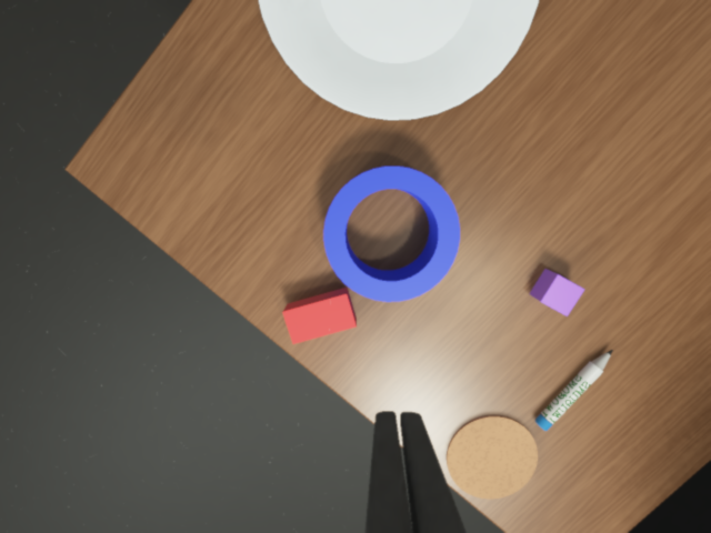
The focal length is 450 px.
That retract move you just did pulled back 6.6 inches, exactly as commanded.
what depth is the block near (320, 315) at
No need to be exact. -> 16 inches
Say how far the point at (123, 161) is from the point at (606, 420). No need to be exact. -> 20 inches
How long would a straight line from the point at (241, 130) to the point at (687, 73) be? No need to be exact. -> 15 inches
